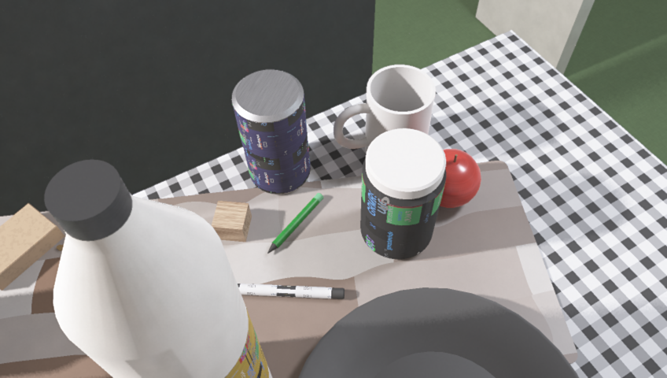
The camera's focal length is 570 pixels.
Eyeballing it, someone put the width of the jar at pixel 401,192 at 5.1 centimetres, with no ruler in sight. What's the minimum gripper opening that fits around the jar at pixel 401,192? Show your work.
Depth ≈ 48.6 cm
Edges: (361, 192), (441, 195)
Apparent span = √((441 - 361)² + (195 - 192)²) = 80 px
Physical span = depth · apparent span / focal length = 48.6 · 80 / 570 = 6.8 cm
